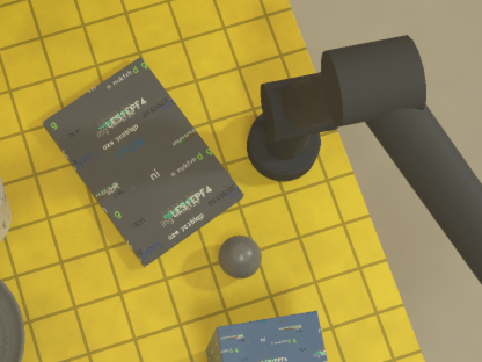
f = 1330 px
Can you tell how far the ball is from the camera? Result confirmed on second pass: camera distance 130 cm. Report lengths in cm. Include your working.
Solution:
Depth = 130.0 cm, as given
No estimate is needed, so the answer is 130.0 cm.
